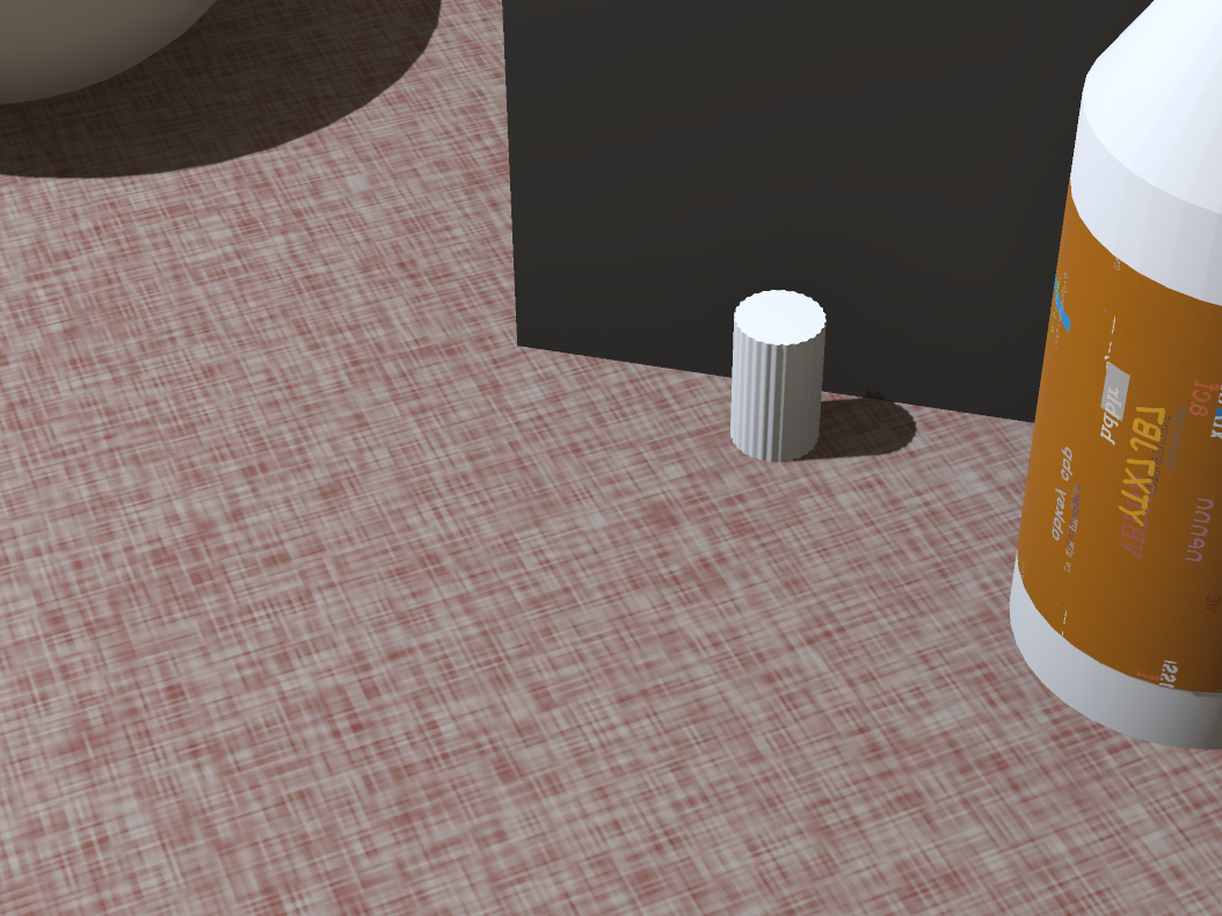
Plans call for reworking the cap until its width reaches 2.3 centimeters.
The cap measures 1.8 centimeters across.
